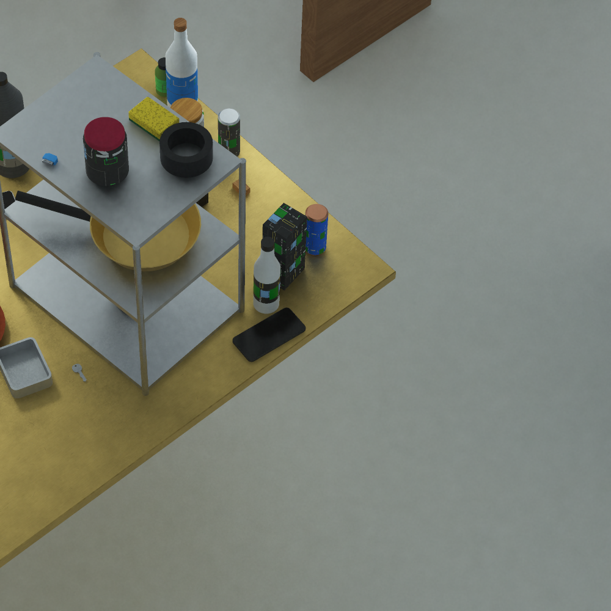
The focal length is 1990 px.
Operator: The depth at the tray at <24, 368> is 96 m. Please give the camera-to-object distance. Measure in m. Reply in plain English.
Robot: That 96 m doesn't fit this picture. I'd estimate 4.43 m.
